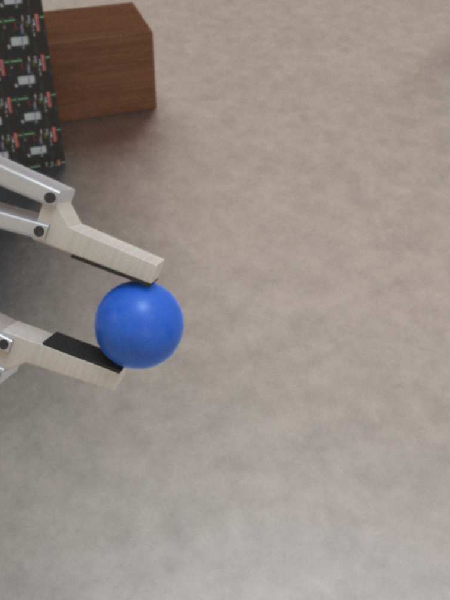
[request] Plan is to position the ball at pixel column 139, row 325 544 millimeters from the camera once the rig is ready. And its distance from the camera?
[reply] Approx. 314 millimeters.
